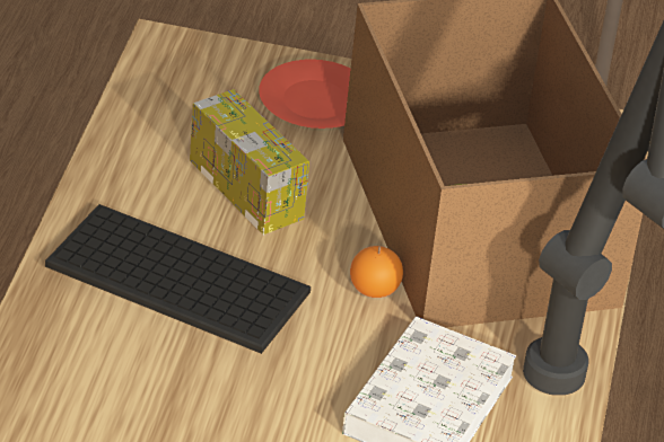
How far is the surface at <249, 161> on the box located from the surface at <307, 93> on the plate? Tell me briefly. About 0.29 metres, straight-line.
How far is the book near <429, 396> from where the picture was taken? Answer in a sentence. The book near <429, 396> sits about 2.79 metres away.
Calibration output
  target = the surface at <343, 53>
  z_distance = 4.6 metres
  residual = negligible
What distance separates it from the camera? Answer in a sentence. The camera is 4.6 metres from the surface at <343, 53>.
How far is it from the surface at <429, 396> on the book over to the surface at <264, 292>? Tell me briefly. Straight line: 0.27 metres.
